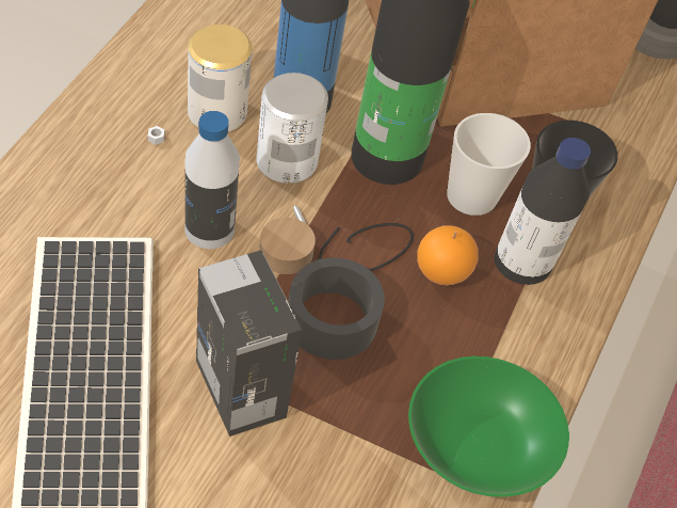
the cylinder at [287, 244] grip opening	60 millimetres
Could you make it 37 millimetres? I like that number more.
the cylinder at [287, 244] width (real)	60 millimetres
